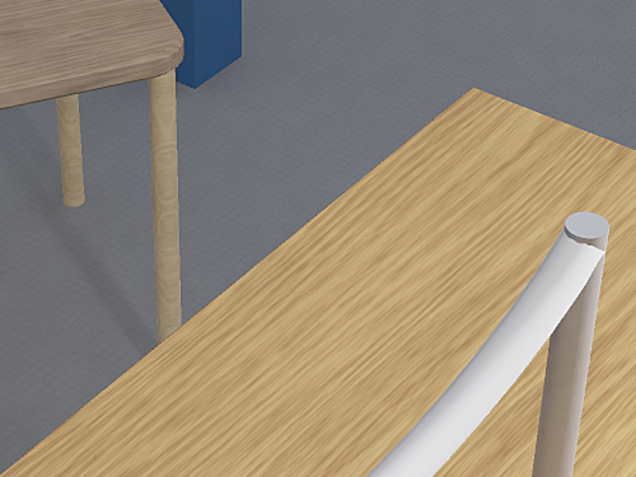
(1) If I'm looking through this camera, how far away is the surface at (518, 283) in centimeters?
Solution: It's about 102.2 centimeters away.
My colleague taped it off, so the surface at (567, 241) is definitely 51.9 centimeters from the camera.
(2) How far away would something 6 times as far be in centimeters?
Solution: That would be 311.4 centimeters.
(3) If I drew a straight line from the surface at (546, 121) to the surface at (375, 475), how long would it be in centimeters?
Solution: Straight line: 55.6 centimeters.
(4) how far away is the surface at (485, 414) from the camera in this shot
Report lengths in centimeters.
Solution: Depth: 52.4 centimeters.
